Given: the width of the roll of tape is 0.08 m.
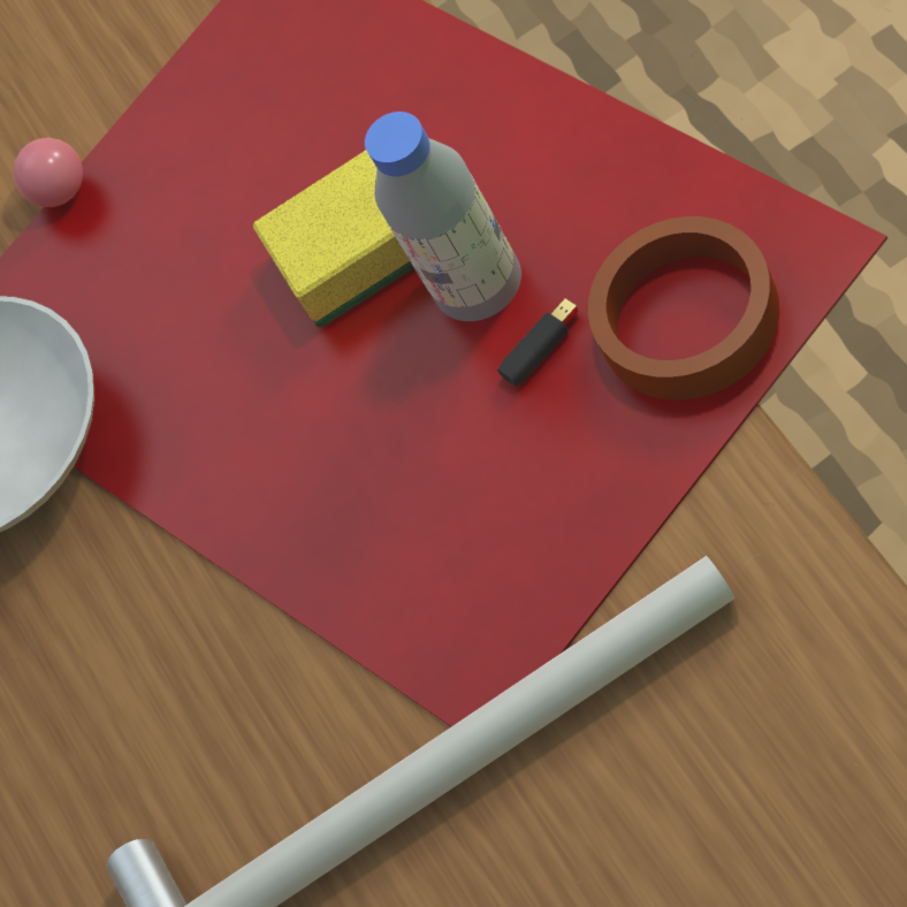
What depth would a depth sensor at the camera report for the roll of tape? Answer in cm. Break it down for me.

Actual span ≈ 8.0 cm (from the question)
Edges: (599, 345), (768, 270)
Span in the image = sqrt((768 - 599)^2 + (345 - 270)^2) = 185 px
Focal length ≈ 2900 px
Distance = focal length * actual span / span in the image = 2900 * 8.0 / 185 = 125.4 cm
